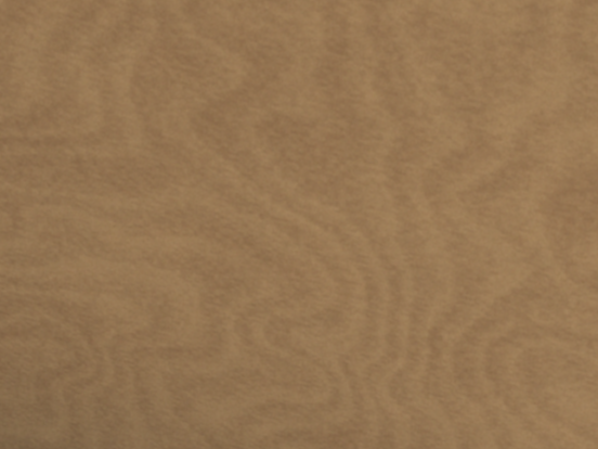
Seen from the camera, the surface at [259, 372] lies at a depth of 360 mm.
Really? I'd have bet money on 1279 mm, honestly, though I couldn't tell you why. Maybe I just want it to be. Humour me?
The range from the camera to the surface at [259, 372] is 360 mm.
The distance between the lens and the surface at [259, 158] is 316 mm.
